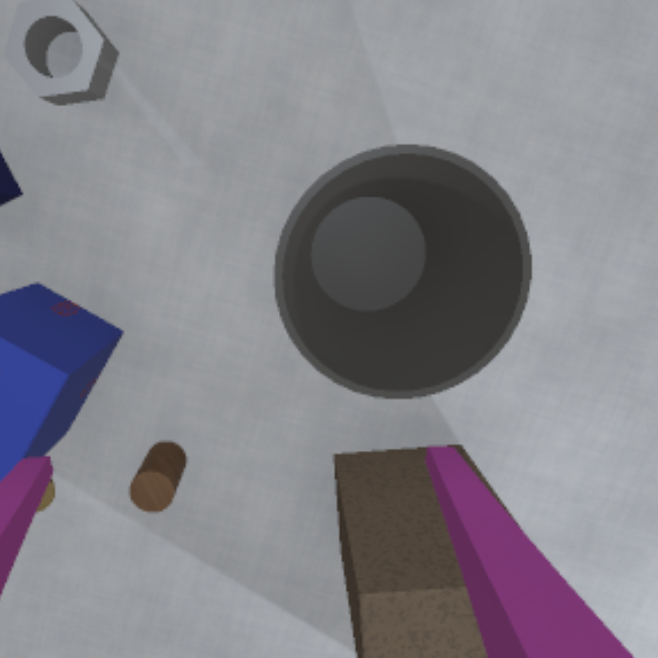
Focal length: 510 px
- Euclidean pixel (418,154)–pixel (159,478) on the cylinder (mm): 183
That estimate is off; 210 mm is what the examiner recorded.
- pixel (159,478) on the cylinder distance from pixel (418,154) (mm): 210
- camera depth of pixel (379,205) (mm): 279
